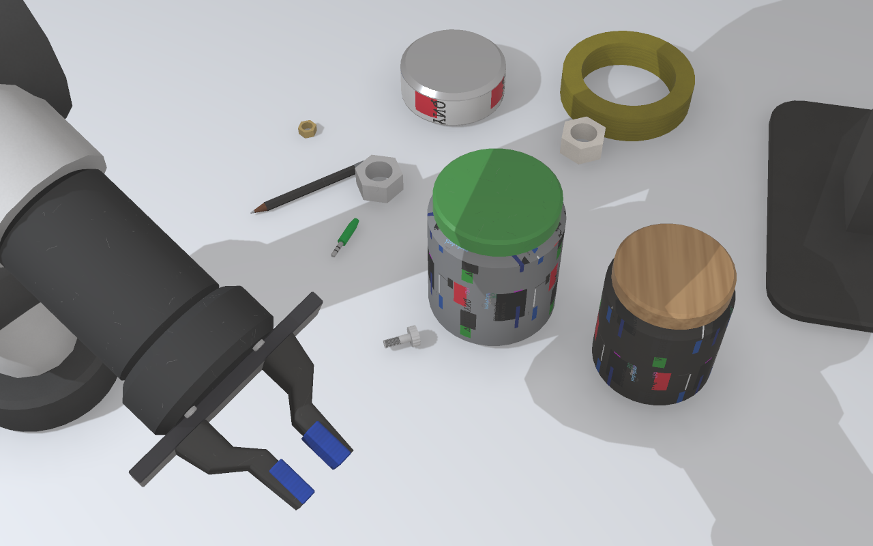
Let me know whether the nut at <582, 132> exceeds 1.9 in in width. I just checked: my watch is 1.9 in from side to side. Nope
